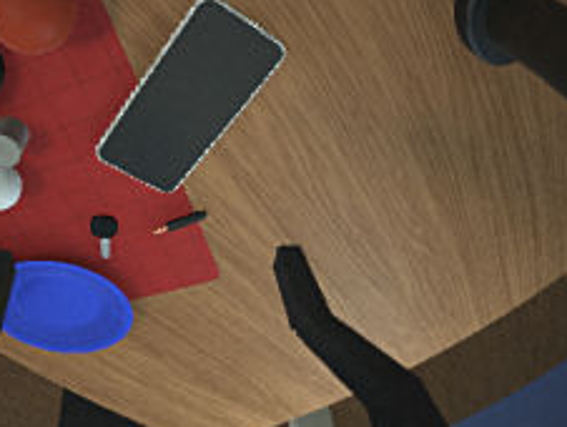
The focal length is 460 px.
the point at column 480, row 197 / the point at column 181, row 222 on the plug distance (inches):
12.5
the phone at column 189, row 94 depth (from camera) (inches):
12.3
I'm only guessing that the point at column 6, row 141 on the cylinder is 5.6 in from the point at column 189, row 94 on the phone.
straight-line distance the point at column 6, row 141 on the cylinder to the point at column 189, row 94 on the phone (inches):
5.4
